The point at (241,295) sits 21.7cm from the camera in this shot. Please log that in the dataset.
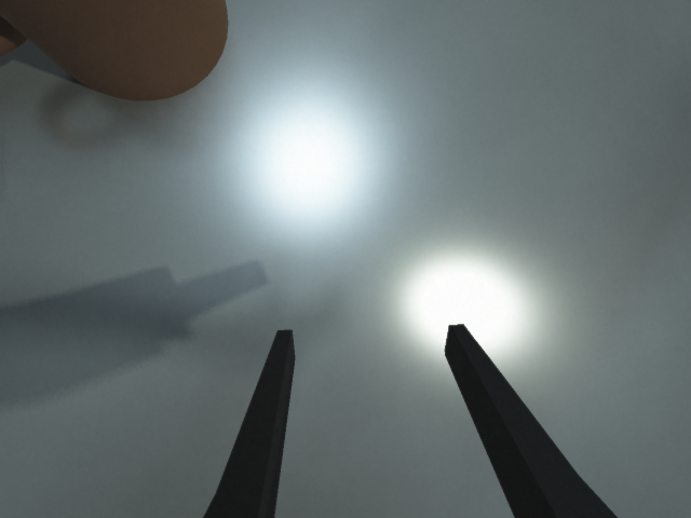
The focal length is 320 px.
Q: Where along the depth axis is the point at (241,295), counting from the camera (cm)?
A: Depth: 21.7cm.
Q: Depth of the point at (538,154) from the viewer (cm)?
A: The depth is 26.3cm.
